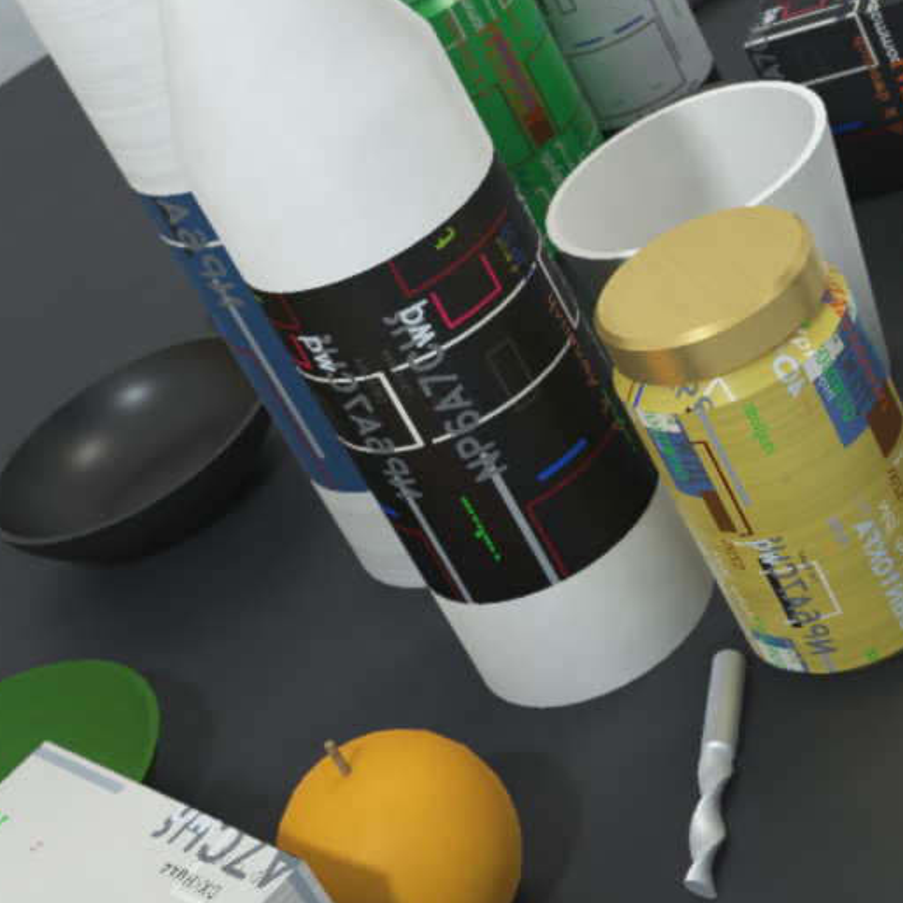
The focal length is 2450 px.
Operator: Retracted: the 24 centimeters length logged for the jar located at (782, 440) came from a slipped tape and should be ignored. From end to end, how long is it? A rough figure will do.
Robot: about 13 centimeters
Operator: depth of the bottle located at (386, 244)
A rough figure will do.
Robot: about 62 centimeters
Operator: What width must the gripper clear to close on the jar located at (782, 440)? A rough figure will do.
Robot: about 6 centimeters
